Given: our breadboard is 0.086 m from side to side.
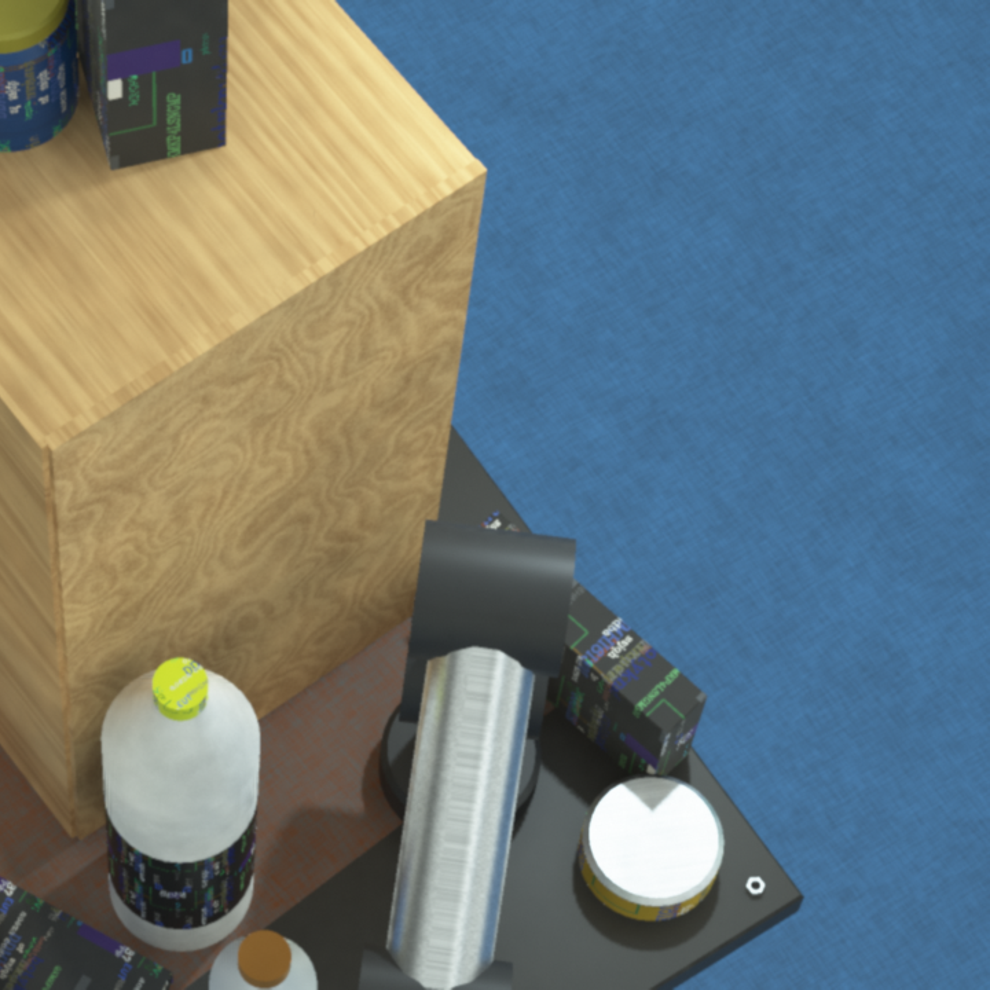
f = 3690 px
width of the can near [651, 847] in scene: 0.08 m
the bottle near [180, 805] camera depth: 2.02 m
